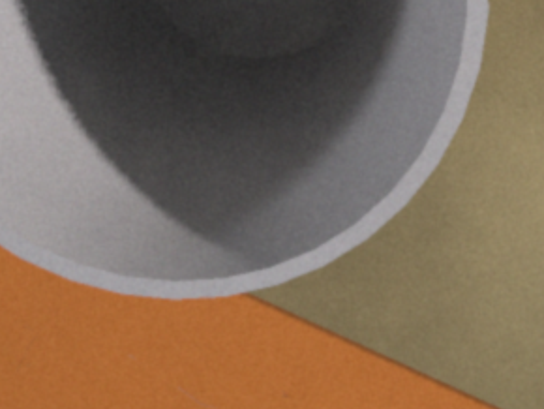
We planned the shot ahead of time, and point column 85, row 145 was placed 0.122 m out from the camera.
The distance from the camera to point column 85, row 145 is 0.122 m.
